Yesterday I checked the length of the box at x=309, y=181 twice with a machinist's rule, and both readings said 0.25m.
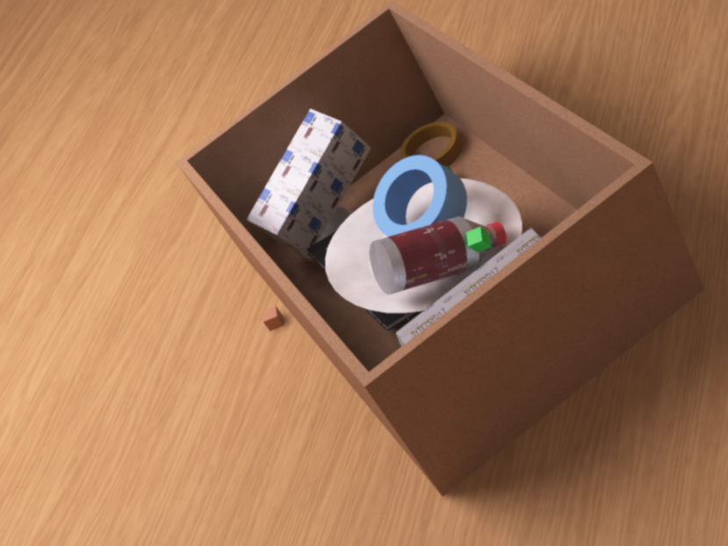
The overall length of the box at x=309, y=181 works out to 0.25m.
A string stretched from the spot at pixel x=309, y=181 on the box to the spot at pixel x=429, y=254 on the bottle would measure 0.41m.
